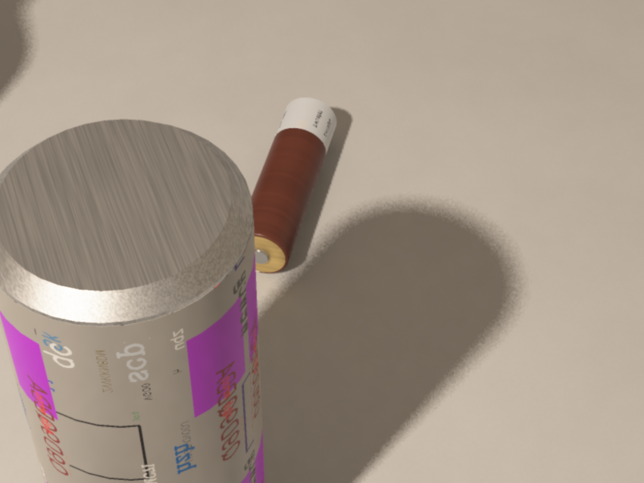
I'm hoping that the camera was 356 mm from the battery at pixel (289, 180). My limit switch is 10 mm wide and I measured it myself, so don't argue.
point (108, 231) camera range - 236 mm.
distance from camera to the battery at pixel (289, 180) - 407 mm.
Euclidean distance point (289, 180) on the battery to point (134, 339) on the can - 182 mm.
